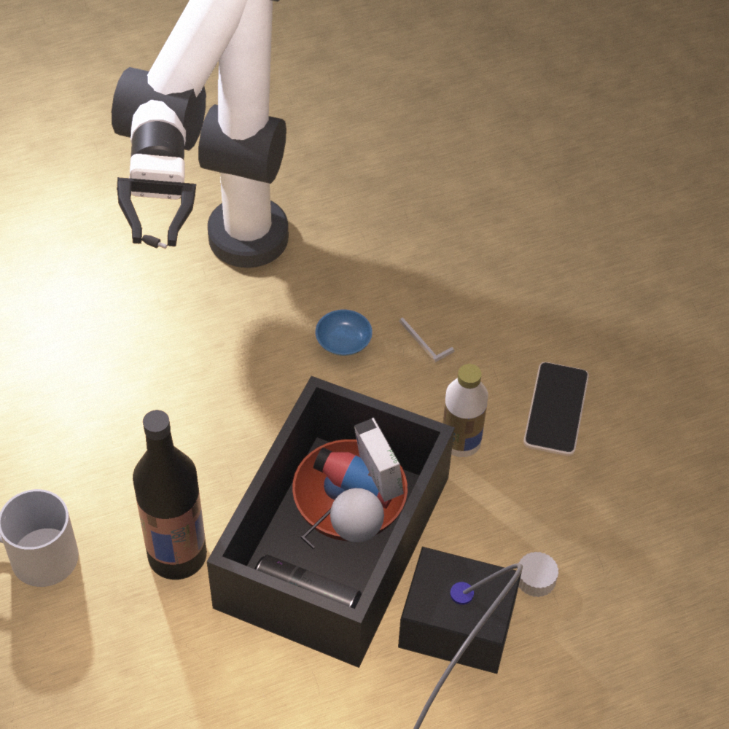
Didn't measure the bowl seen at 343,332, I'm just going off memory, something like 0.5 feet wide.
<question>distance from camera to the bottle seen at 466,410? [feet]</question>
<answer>6.4 feet</answer>
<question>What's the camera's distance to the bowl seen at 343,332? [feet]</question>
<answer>7.1 feet</answer>
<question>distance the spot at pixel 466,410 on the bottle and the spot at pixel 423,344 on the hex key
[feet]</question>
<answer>0.7 feet</answer>
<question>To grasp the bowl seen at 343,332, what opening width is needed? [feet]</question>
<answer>0.3 feet</answer>
